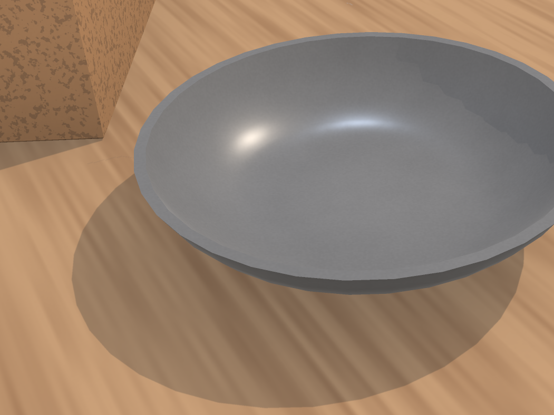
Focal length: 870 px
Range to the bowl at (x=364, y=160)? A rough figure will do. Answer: about 25 centimetres
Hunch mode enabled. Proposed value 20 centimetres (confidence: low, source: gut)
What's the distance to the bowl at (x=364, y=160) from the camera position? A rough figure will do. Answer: about 25 centimetres
